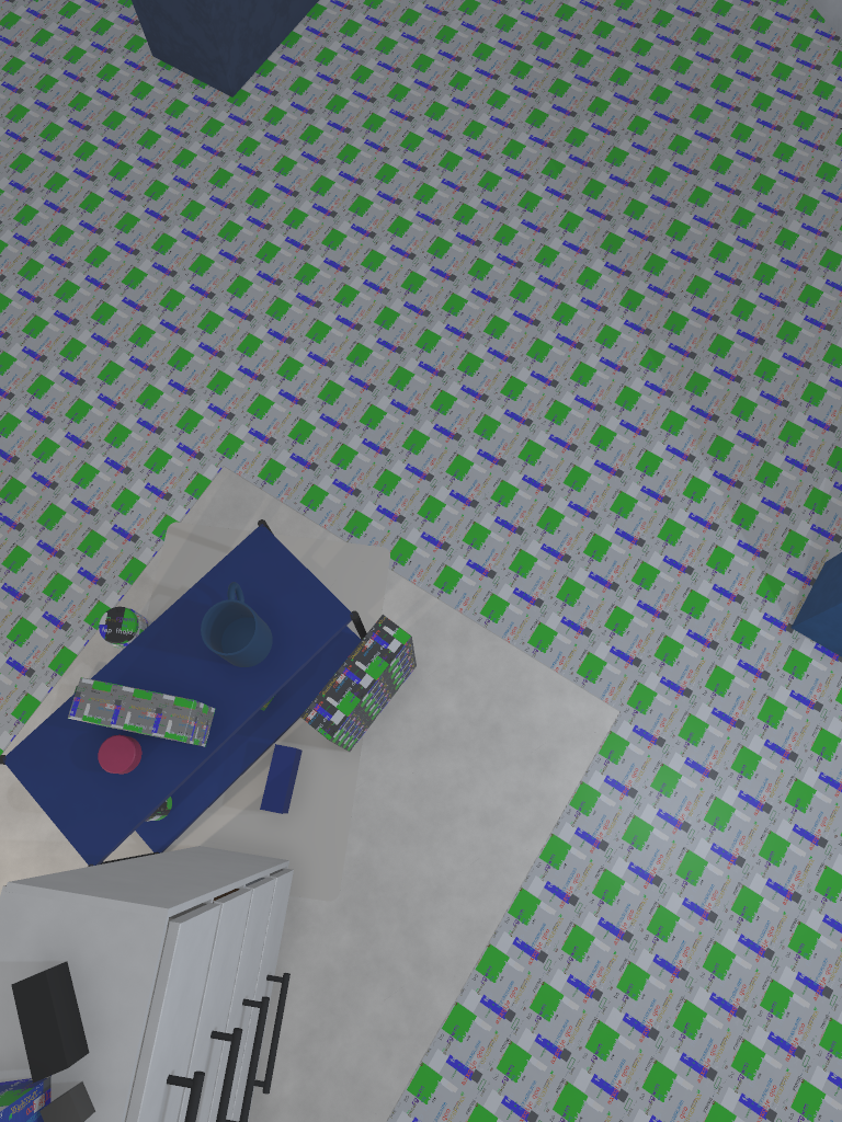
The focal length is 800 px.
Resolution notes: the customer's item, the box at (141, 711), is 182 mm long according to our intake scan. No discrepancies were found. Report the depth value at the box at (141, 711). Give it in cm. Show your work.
Actual size = 18.2 cm, as given
Opposite edges: (74, 698), (209, 725)
Size in pixels = sqrt((209 - 74)**2 + (725 - 698)**2) = 138 px
Distance from the camera = focal length * actual size / size in pixels = 800 * 18.2 / 138 = 105.5 cm
